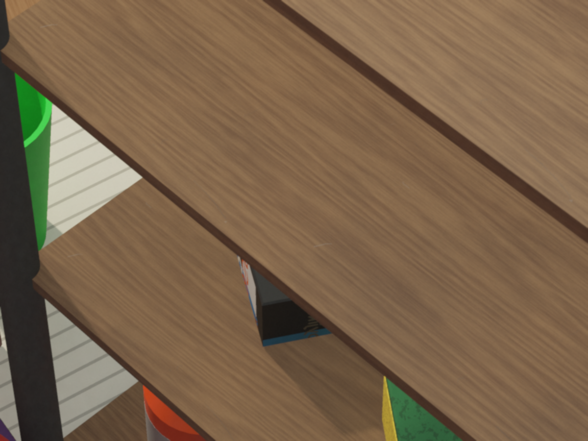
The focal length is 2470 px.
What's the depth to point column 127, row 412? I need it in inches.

46.1 in

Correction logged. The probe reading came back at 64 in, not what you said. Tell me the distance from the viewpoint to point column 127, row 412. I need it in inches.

64 in

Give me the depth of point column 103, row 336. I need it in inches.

56 in

